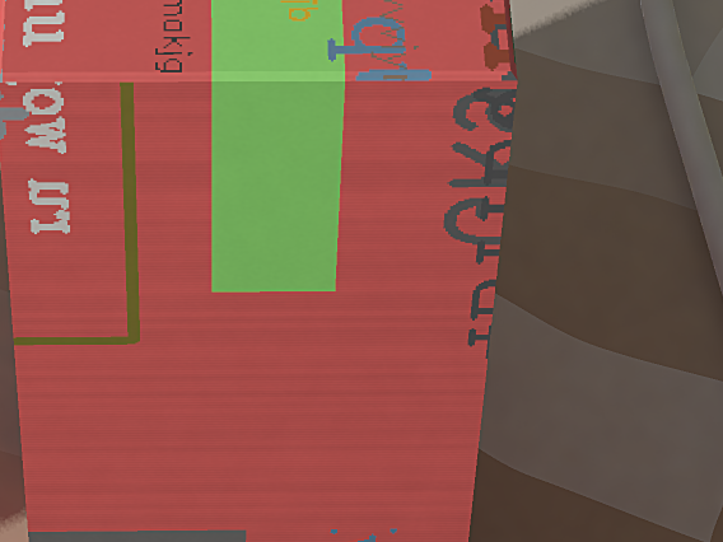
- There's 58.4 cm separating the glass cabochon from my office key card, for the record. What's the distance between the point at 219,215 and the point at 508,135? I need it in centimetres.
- 3.6 cm
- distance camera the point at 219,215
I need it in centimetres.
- 36.8 cm
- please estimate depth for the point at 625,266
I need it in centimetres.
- 61 cm
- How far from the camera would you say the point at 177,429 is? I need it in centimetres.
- 40 cm
